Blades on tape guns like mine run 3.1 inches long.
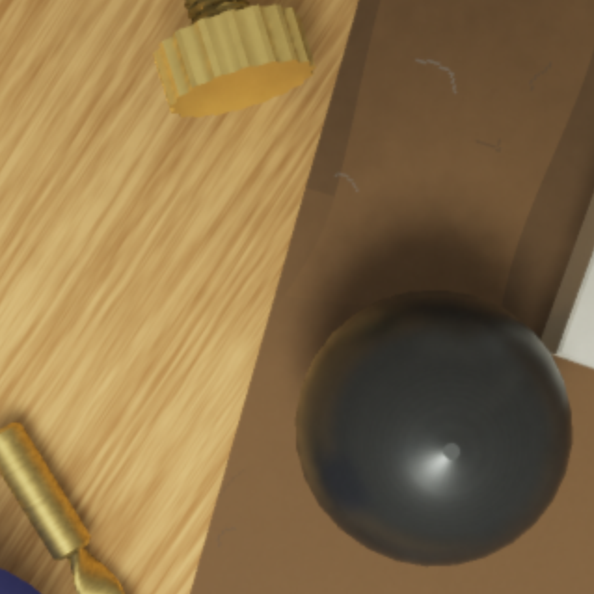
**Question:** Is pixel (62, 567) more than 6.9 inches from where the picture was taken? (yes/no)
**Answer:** Yes

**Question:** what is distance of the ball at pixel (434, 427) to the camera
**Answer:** Around 6.7 inches.

